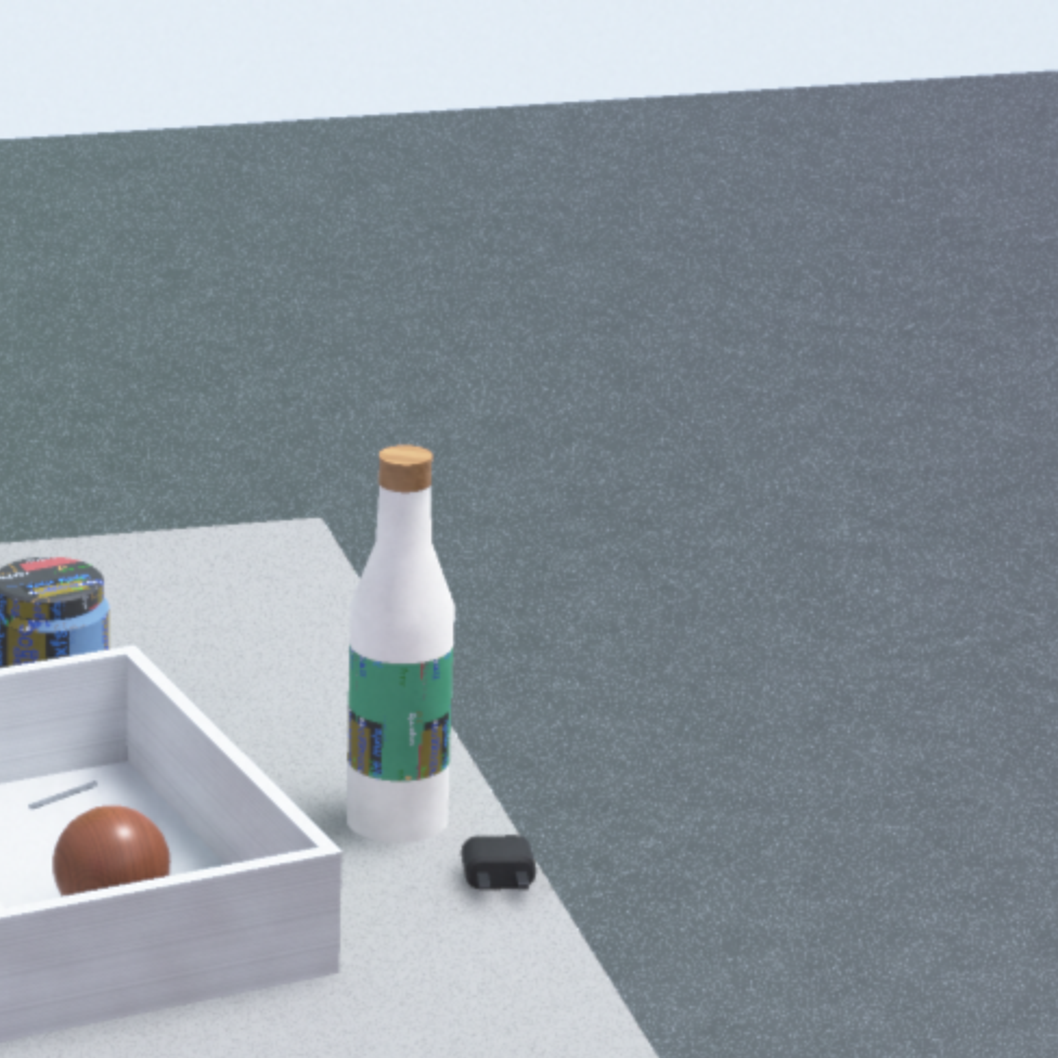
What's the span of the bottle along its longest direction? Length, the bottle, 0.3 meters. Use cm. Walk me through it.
Real size = 30.0 cm, as given
Answer: 30.0 cm
